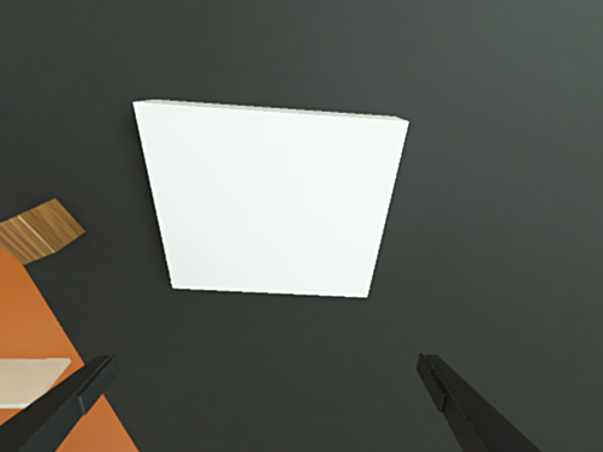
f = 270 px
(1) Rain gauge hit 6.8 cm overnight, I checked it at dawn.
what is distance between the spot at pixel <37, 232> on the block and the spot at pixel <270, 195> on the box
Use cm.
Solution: approx. 25.1 cm
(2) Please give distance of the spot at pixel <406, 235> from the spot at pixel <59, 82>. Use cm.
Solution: approx. 40.2 cm
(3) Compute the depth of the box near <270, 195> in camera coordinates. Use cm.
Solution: approx. 27.3 cm
